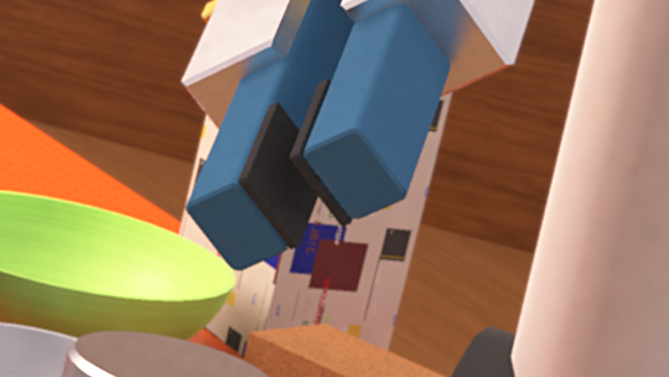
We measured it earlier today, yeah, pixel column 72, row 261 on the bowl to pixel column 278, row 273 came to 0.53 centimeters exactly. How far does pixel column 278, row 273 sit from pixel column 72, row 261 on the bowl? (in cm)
That 0.53 centimeters doesn't fit this picture. I'd estimate 9.7 centimeters.
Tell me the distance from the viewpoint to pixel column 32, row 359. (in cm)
137.2 centimeters
